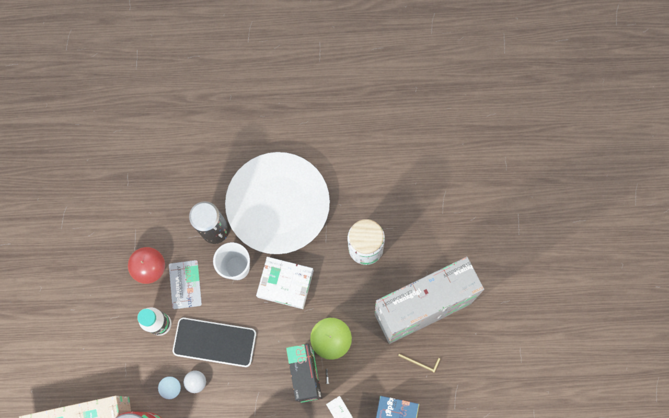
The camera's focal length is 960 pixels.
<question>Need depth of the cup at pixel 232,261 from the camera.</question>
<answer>About 1.79 m</answer>
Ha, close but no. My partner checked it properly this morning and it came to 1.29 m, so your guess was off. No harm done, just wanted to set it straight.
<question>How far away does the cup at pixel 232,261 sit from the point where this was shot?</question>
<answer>1.29 m</answer>
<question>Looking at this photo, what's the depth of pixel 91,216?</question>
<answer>About 1.31 m</answer>
